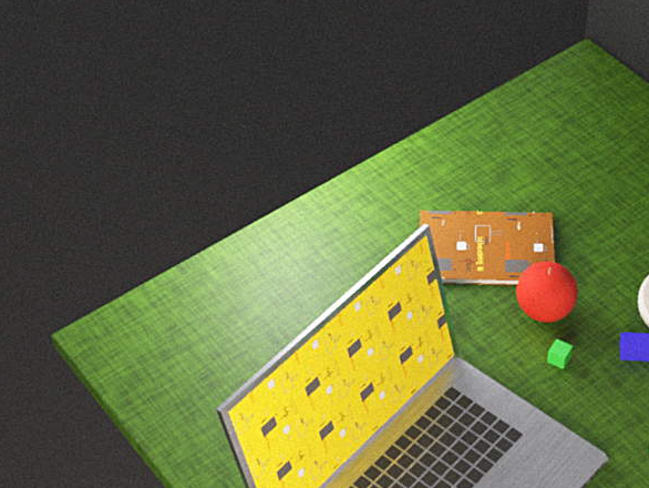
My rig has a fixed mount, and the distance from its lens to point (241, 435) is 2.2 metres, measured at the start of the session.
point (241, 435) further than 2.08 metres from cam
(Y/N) Y.
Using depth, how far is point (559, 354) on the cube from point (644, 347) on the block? 0.15 metres.
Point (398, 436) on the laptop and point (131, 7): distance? 3.02 metres.
